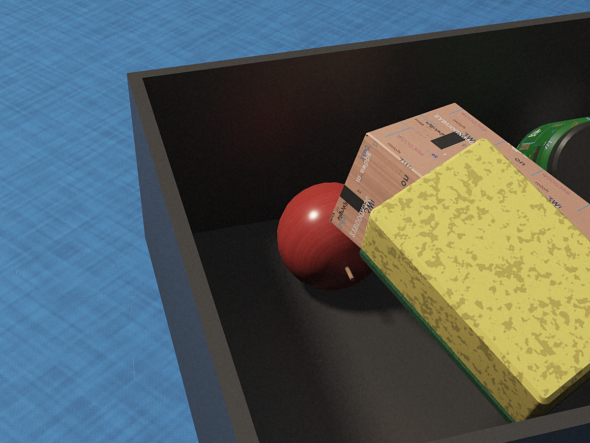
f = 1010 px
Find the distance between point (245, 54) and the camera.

0.833 metres

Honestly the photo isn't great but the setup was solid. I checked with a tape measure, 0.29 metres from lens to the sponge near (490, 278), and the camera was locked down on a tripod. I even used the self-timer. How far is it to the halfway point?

0.145 metres

